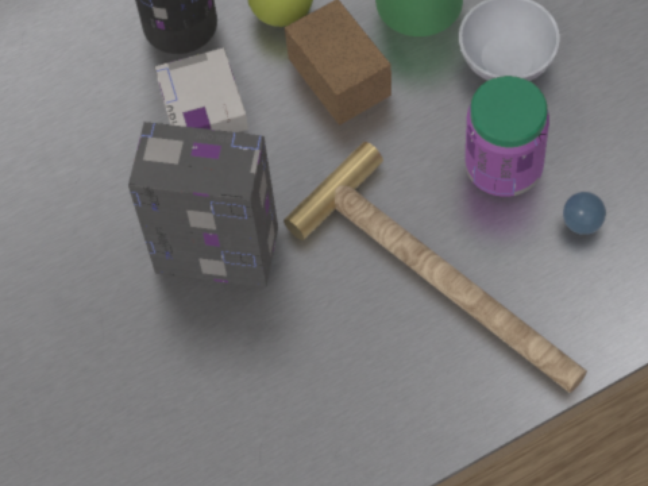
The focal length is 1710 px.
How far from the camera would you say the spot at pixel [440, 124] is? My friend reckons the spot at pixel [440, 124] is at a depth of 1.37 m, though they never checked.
1.65 m
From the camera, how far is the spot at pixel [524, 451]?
2.48 m
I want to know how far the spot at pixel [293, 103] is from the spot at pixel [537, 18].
0.25 m
